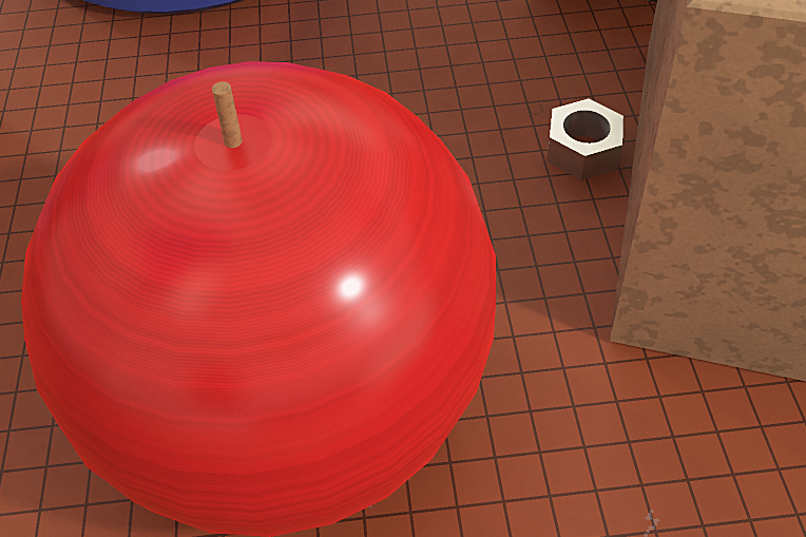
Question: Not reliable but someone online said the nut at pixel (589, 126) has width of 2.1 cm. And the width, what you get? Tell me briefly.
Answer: 1.6 cm wide.

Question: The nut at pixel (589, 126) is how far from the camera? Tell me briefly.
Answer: About 22.6 cm.

